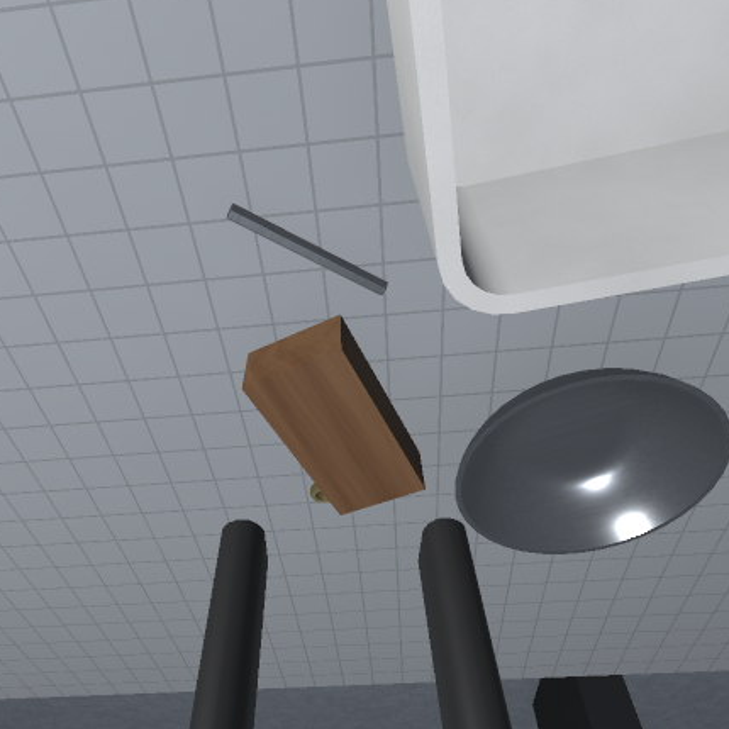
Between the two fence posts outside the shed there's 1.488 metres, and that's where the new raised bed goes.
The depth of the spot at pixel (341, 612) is 0.431 metres.
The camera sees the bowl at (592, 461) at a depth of 0.332 metres.
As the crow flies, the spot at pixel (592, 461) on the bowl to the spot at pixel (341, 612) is 0.221 metres.
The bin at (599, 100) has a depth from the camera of 0.217 metres.
